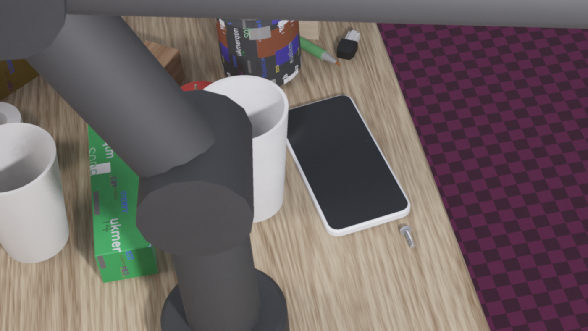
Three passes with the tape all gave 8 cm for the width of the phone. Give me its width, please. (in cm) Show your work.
Physical span = 8.0 cm (from the question)
No estimate is needed, so the answer is 8.0 cm.
